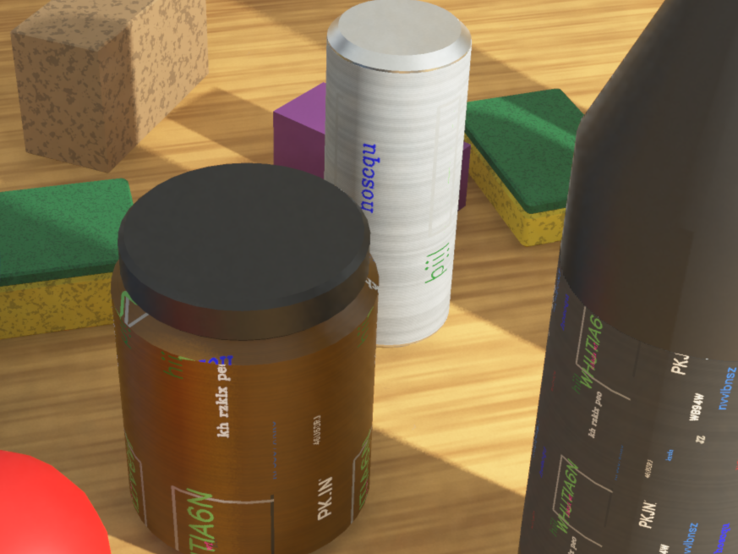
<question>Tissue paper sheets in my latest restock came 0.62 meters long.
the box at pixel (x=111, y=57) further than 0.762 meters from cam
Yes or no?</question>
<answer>No.</answer>
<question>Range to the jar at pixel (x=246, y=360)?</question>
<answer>Approximately 0.423 meters.</answer>
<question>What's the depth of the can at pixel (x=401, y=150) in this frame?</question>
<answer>Approximately 0.516 meters.</answer>
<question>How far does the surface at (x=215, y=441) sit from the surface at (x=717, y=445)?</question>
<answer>Approximately 0.159 meters.</answer>
